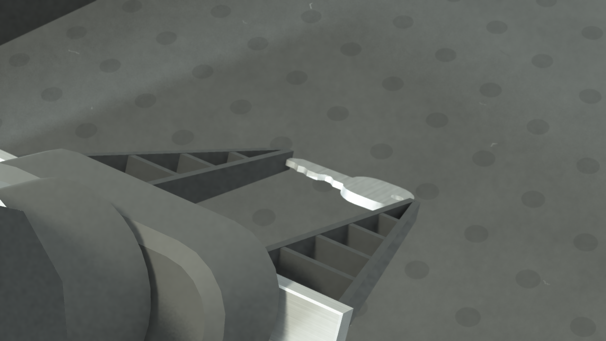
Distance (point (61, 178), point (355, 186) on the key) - 13 centimeters
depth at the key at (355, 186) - 45 centimeters
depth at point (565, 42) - 90 centimeters
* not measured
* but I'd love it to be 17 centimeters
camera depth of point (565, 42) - 90 centimeters
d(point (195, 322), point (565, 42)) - 60 centimeters
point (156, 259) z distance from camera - 33 centimeters
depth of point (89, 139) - 86 centimeters
